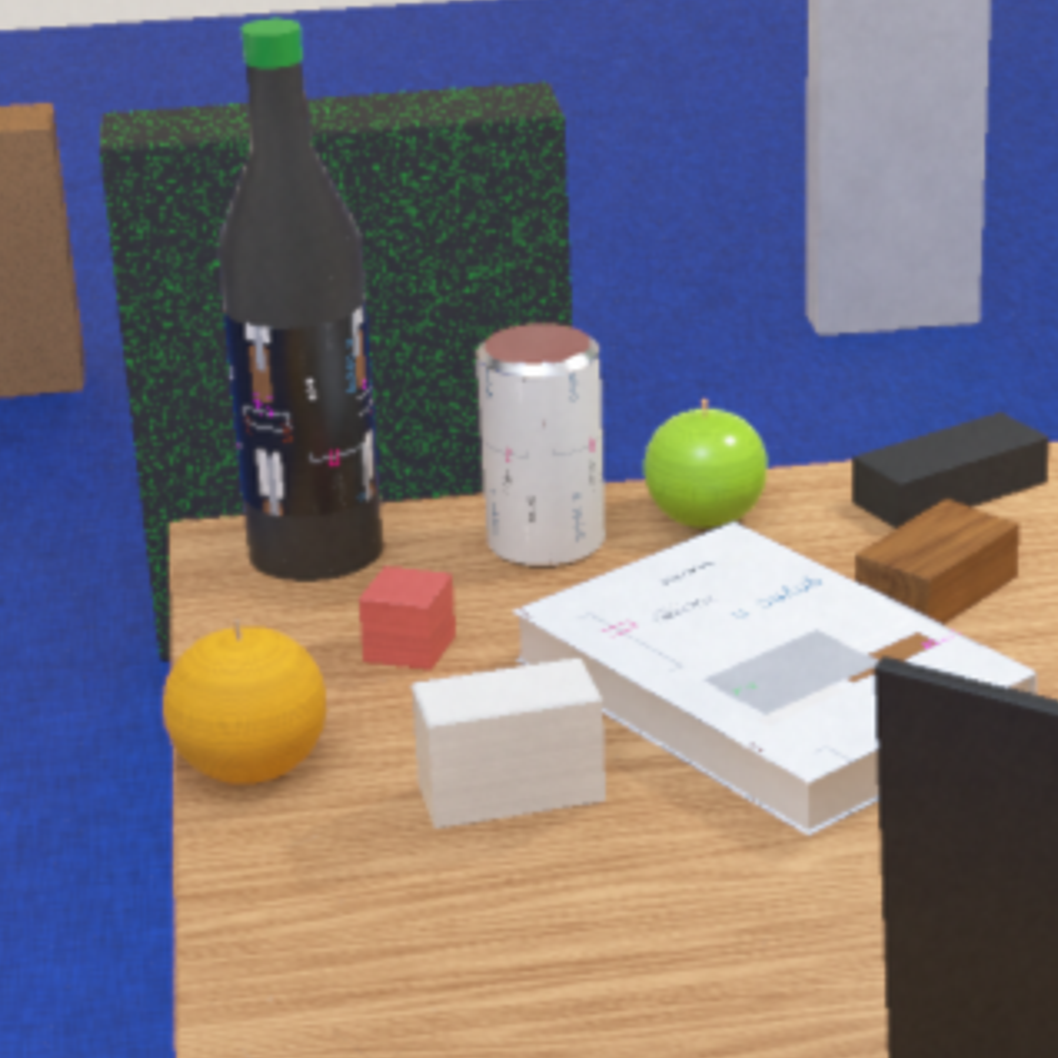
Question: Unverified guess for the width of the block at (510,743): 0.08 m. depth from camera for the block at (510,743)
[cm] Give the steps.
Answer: Actual size ≈ 8.5 cm
Edges: (418, 757), (599, 729)
Size in pixels = √((599 − 418)² + (757 − 729)²) = 183 px
Focal length ≈ 2700 px
Depth = focal length × actual size ÷ size in pixels = 2700 × 8.5 ÷ 183 = 125.4 cm
